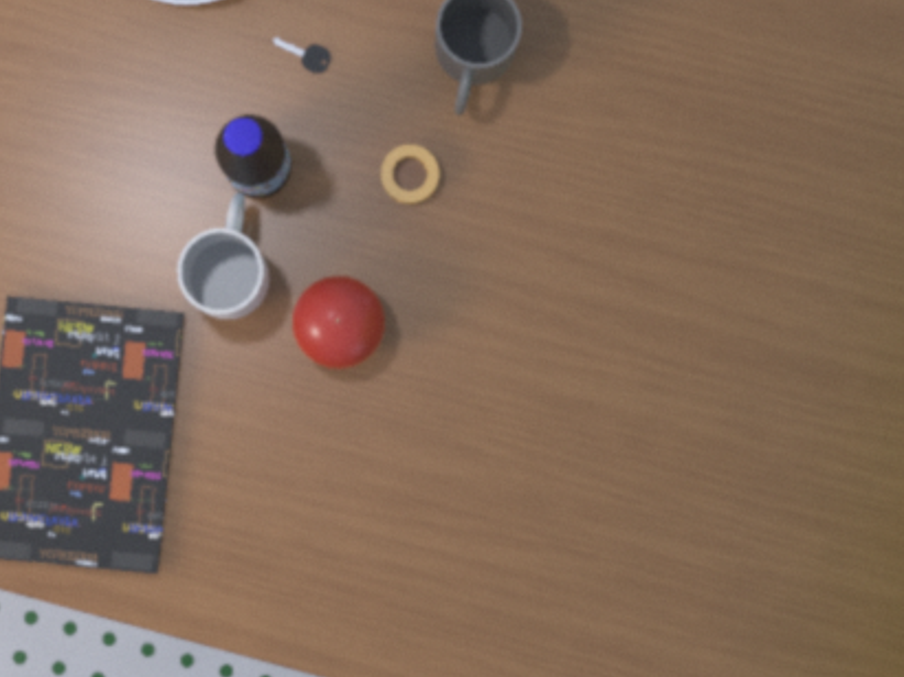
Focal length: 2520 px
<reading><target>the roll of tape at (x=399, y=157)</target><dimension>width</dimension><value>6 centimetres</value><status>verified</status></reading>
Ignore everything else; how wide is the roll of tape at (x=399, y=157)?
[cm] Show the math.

True size ≈ 6.0 cm (given)
There's nothing to calculate: the width is 6.0 cm.
